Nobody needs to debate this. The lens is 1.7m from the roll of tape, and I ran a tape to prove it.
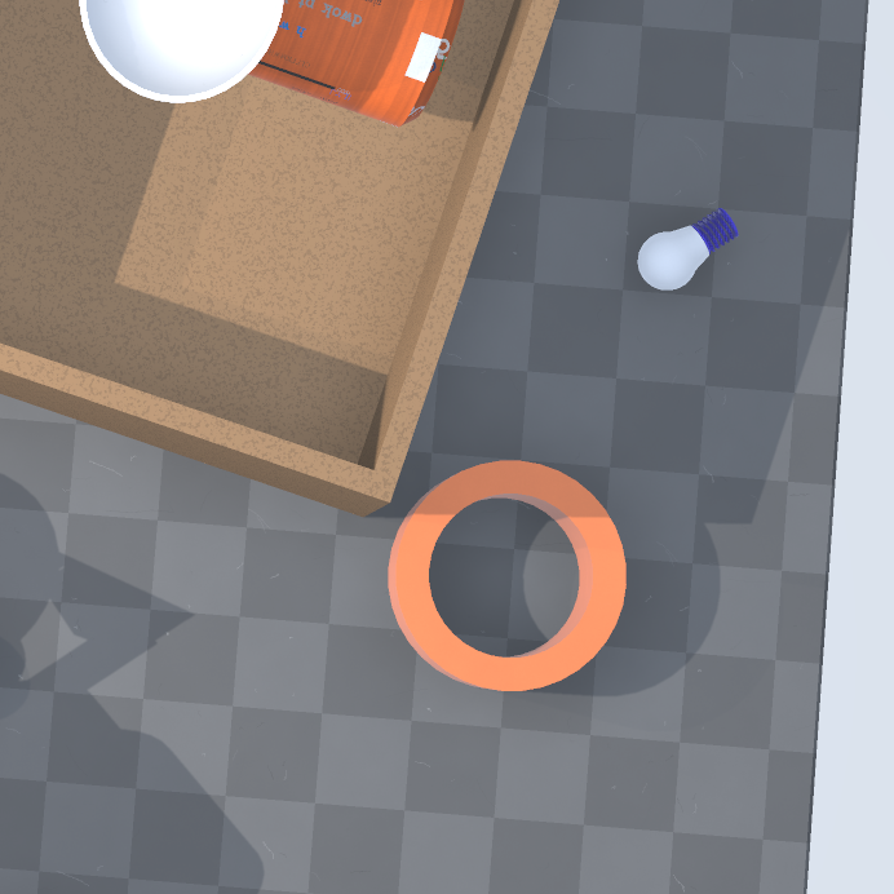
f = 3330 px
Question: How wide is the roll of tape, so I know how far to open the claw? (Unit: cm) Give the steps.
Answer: Distance ≈ 170.0 cm (as stated)
Opposite edges: (389, 576), (625, 576)
Apparent span = 625 - 389 = 236 px
Real span = distance * apparent span / focal length = 170.0 * 236 / 3330 = 12.0 cm
